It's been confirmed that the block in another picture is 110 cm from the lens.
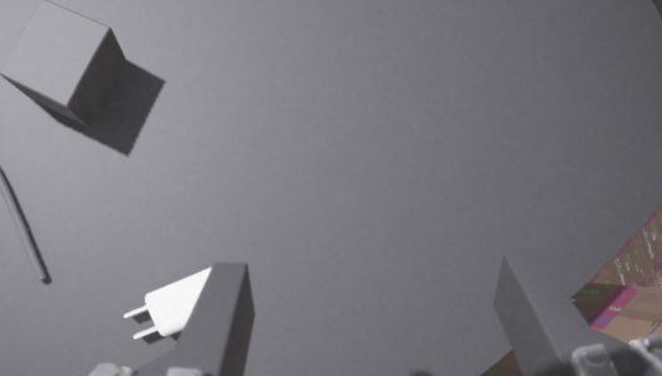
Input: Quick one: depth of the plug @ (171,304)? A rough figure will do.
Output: 23 cm.
